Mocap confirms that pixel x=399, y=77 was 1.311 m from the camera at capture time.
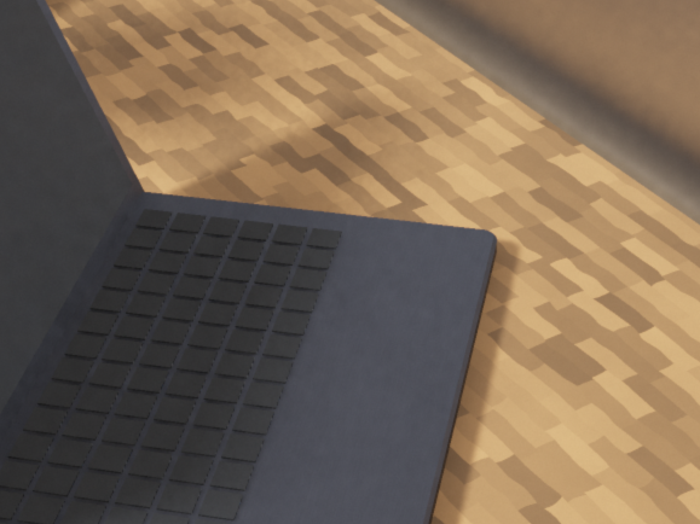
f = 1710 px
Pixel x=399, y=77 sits 1.311 m from the camera.
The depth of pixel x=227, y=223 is 1.122 m.
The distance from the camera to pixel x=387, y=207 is 1.166 m.
